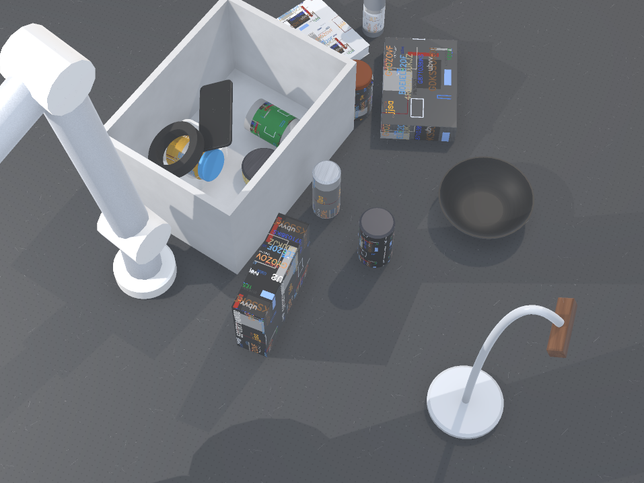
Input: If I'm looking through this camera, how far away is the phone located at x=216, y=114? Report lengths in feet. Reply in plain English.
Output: The phone located at x=216, y=114 sits 7.4 feet from the camera.
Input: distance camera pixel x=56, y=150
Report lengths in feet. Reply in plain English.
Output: The distance from the camera to pixel x=56, y=150 is 7.9 feet.
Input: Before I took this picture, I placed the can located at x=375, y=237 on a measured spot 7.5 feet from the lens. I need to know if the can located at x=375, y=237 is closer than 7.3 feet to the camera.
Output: No.
